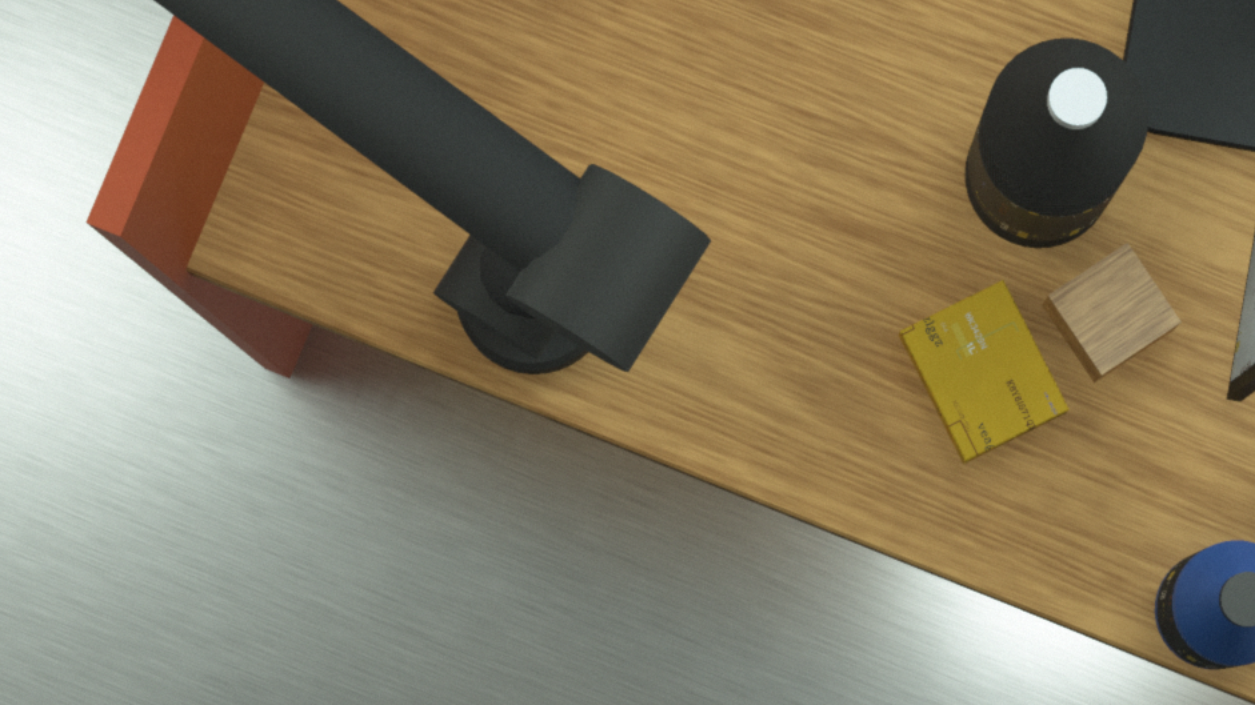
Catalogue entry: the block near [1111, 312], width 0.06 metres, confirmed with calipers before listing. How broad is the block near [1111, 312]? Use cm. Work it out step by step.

True size = 6.0 cm (your figure)
No estimate is needed, so the answer is 6.0 cm.
